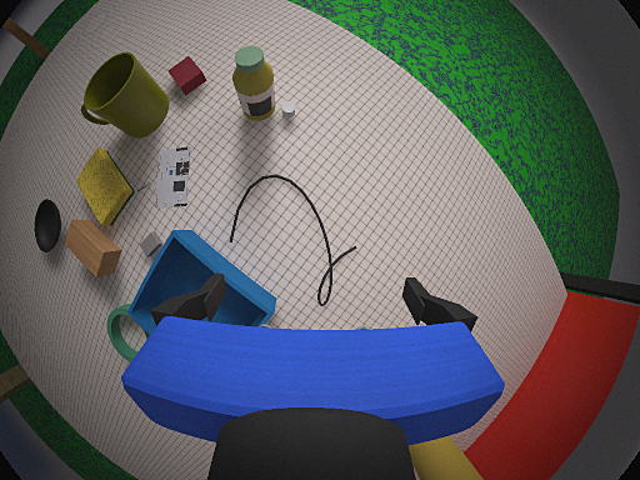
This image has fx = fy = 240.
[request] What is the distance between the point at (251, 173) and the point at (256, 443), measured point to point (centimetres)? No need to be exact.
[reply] They're about 31 centimeters apart.
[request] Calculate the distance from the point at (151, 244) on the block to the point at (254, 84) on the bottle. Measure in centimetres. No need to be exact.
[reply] About 24 centimeters, straight-line.
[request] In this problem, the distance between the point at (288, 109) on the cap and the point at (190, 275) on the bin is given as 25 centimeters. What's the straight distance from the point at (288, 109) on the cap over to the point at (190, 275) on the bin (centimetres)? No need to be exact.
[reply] It's 25 centimeters.
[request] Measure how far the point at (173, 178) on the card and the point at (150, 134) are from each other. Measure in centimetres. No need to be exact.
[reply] 9 centimeters
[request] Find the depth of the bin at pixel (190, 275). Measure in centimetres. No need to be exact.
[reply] 28 centimeters.
